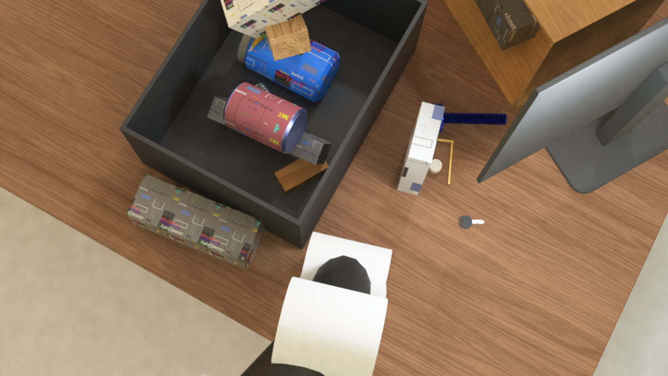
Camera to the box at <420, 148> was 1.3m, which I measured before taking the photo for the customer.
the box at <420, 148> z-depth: 1.3m
